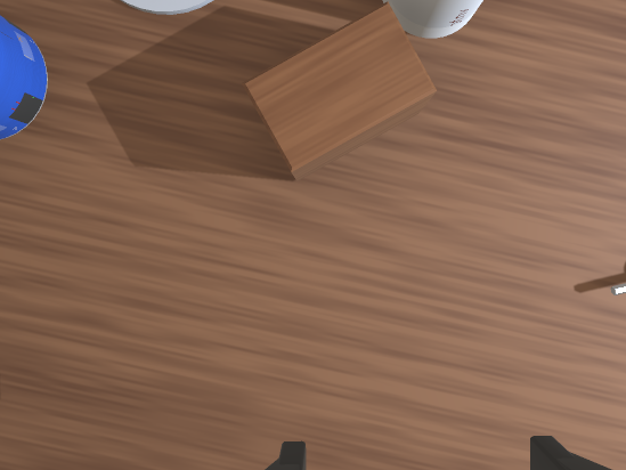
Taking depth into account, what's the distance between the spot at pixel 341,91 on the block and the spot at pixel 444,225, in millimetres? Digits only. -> 97
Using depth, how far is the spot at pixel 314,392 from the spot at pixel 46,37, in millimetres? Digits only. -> 242
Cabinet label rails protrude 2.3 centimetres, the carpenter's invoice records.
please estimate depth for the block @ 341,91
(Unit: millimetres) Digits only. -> 237
